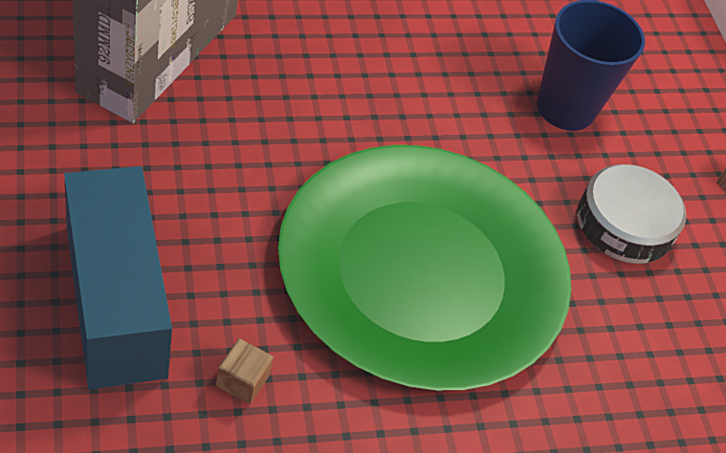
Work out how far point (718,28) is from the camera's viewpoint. About 47.4 inches.
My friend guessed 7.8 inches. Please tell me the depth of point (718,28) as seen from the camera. About 47.4 inches.
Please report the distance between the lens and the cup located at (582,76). About 40.2 inches.
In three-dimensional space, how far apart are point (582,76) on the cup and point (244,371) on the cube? About 15.6 inches.
